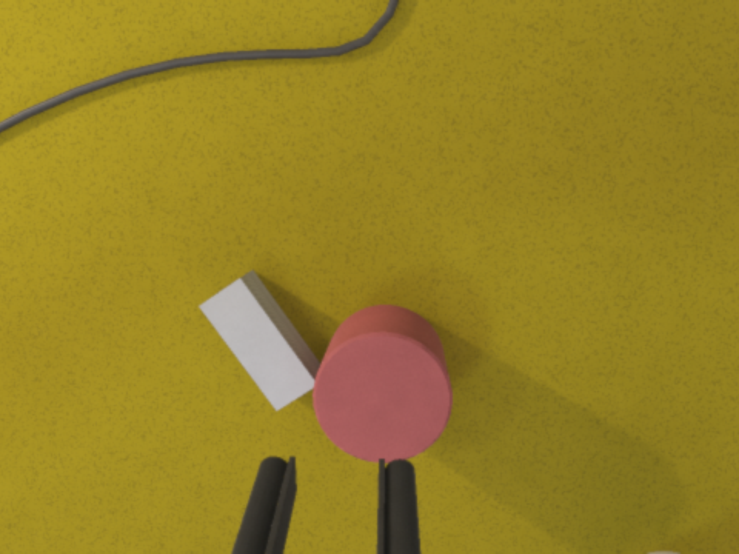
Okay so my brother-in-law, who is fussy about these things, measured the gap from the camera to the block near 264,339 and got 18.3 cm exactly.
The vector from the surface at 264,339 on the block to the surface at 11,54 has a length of 12.7 cm.
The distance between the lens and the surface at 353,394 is 16.4 cm.
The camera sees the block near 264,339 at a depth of 18.3 cm.
